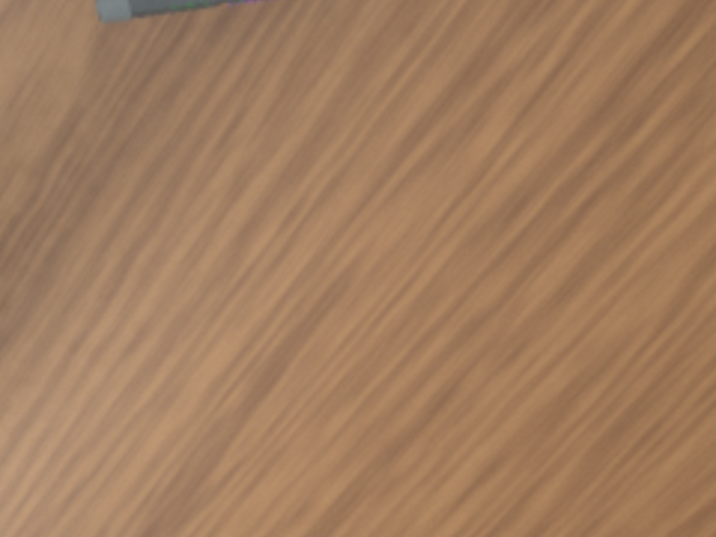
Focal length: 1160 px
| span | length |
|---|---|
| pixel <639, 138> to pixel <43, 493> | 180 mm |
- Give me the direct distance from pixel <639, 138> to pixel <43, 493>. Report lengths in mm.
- As the crow flies, pixel <639, 138> to pixel <43, 493> is 180 mm.
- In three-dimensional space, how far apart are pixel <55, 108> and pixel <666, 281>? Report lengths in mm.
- In the real scene, pixel <55, 108> and pixel <666, 281> are separated by 157 mm, point to point.
